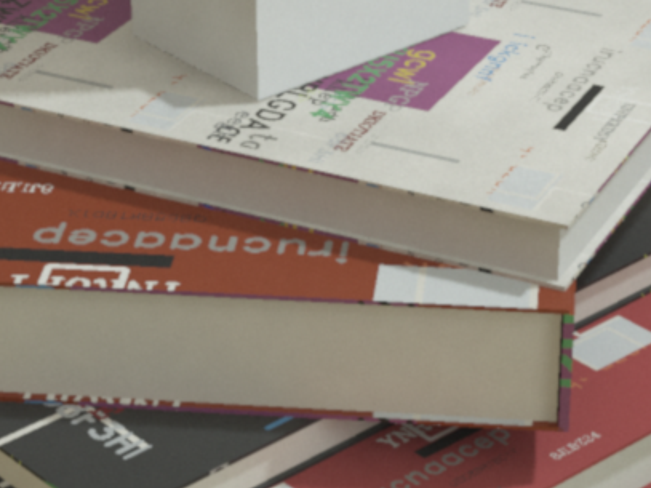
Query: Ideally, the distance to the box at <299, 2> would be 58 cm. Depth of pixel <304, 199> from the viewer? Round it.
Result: 47 cm
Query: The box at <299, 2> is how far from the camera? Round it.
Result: 49 cm
